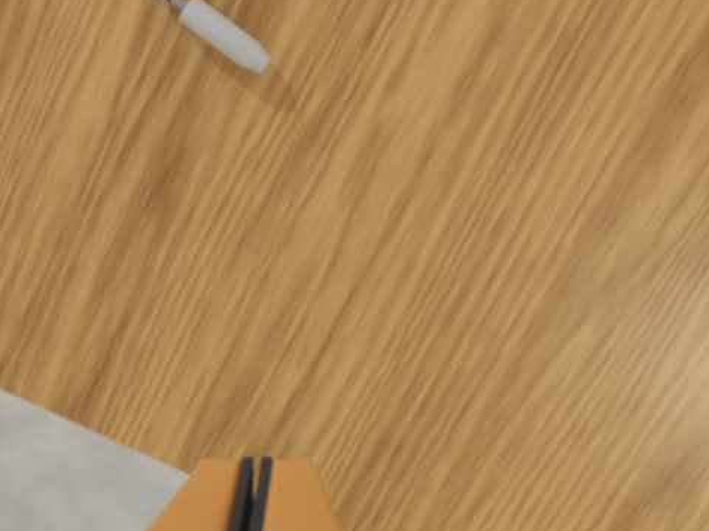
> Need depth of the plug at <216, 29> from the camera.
Seen from the camera, the plug at <216, 29> lies at a depth of 24.7 centimeters.
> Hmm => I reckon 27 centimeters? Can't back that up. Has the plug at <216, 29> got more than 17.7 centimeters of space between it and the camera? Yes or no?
Yes
